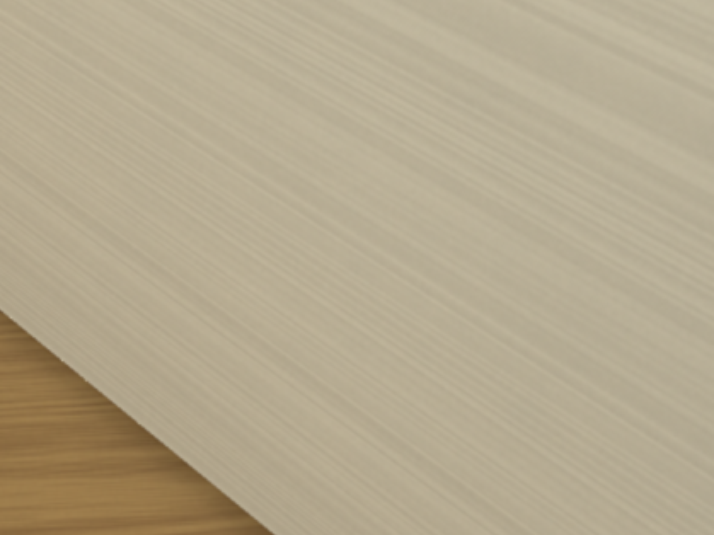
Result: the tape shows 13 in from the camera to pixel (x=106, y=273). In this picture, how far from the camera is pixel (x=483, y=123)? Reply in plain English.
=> 8.9 in.
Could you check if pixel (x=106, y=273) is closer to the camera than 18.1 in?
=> yes
